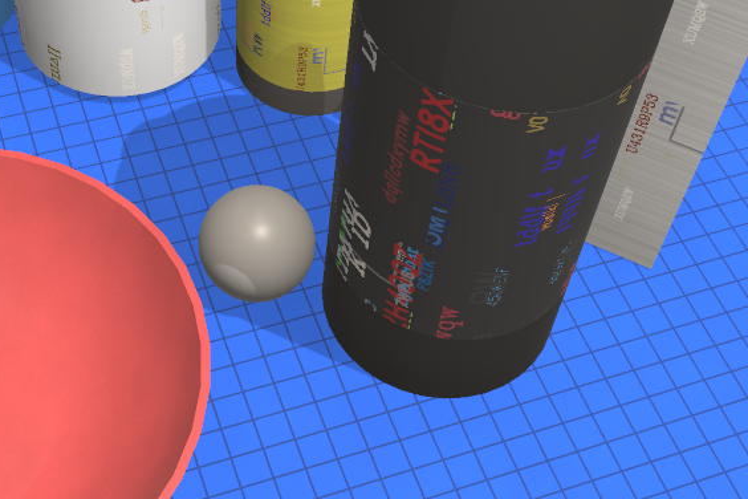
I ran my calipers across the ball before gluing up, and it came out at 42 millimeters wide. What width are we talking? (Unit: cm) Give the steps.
True span ~ 4.2 cm (given)
There's nothing to calculate: the width is 4.2 cm.
